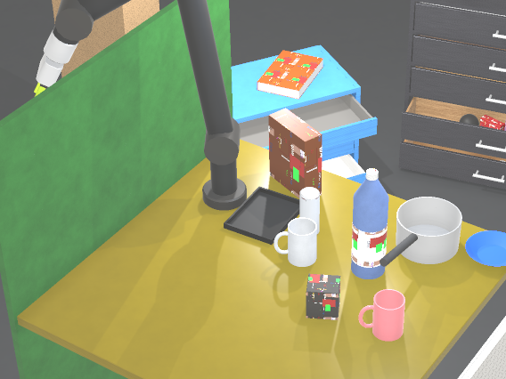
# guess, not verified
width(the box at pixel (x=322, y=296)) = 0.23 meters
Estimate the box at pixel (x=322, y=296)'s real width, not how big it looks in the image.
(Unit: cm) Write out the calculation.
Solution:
Depth ~ 319.4 cm
Endpoints: (306, 297), (339, 297)
Span in the image = 339 - 306 = 33 px
Focal length ~ 1300 px
Actual span = depth * span in the image / focal length = 319.4 * 33 / 1300 = 8.1 cm
